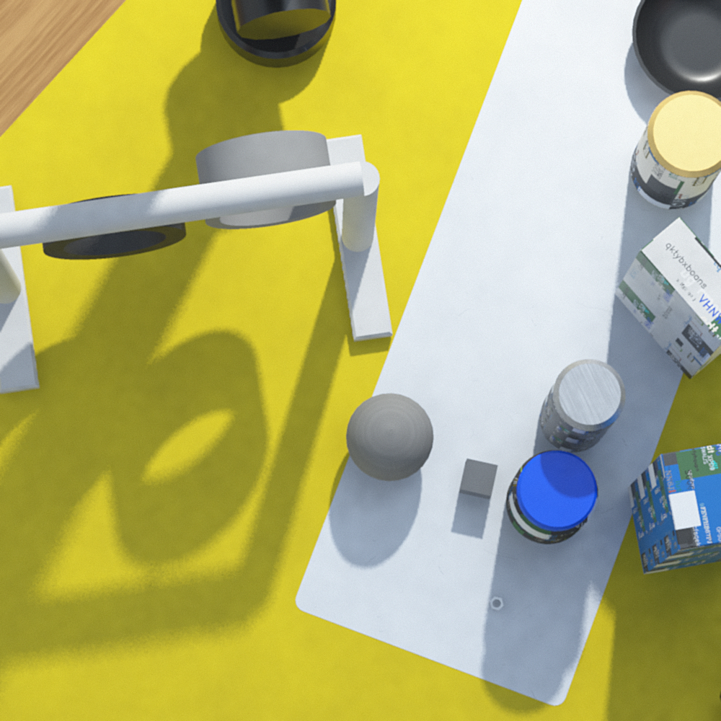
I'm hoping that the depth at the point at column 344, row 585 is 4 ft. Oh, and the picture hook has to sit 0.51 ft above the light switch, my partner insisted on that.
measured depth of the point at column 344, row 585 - 7 ft.
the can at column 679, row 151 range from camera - 7 ft.
